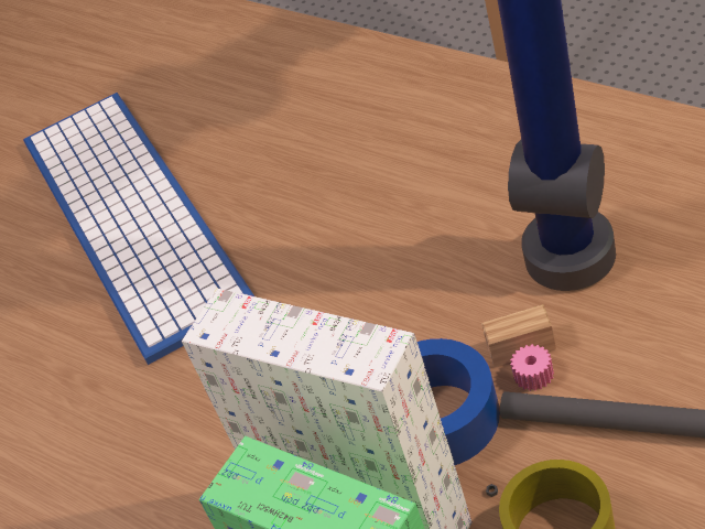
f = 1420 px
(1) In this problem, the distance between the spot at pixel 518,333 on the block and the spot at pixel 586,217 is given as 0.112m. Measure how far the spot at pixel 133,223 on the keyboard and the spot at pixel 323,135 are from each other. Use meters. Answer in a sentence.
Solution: The segment joining the spot at pixel 133,223 on the keyboard and the spot at pixel 323,135 has a length of 0.213m.
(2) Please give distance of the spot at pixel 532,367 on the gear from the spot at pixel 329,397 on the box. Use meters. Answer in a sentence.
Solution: The 3D distance between the spot at pixel 532,367 on the gear and the spot at pixel 329,397 on the box comes to 0.273m.
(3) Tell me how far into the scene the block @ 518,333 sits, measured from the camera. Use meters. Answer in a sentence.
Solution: The block @ 518,333 is at a depth of 1.171m.
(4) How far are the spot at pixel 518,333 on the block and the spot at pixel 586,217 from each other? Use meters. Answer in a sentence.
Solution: The segment joining the spot at pixel 518,333 on the block and the spot at pixel 586,217 has a length of 0.112m.
